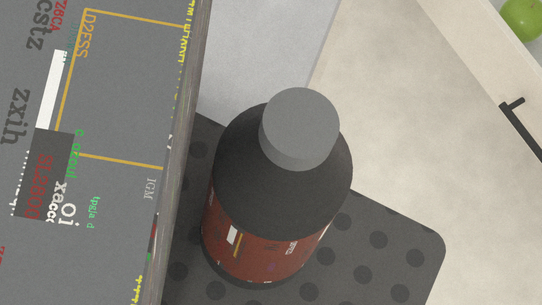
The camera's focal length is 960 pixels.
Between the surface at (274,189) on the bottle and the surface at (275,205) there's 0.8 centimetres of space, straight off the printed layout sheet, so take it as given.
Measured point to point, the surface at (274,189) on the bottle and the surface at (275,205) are 0.8 centimetres apart.
